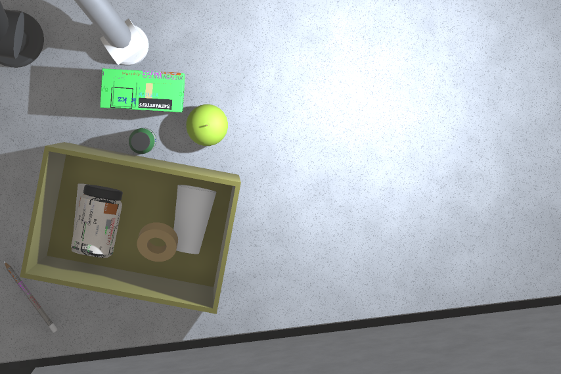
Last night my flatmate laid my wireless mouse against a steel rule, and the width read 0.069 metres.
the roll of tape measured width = 0.06 metres
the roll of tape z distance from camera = 1.92 metres
